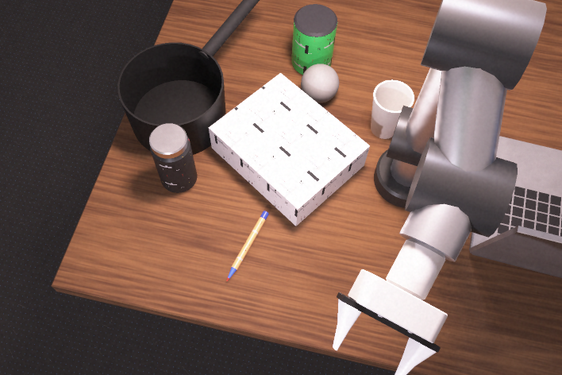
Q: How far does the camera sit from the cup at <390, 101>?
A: 963 millimetres
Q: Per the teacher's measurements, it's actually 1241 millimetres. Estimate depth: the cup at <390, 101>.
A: 1241 millimetres
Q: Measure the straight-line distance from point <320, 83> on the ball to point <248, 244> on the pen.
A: 390 millimetres
